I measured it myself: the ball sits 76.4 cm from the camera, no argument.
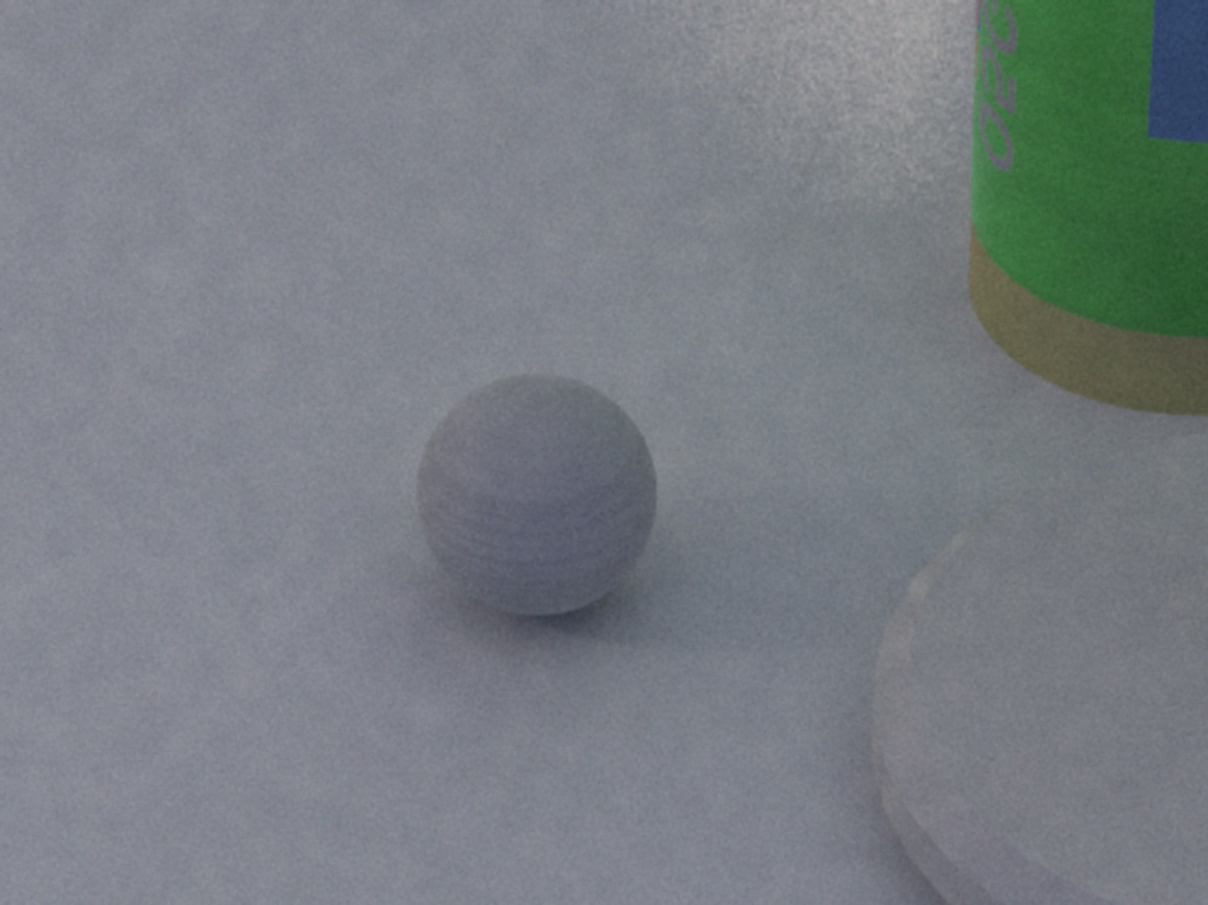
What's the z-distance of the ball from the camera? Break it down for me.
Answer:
Depth = 76.4 cm (as stated)
No estimate is needed, so the answer is 76.4 cm.
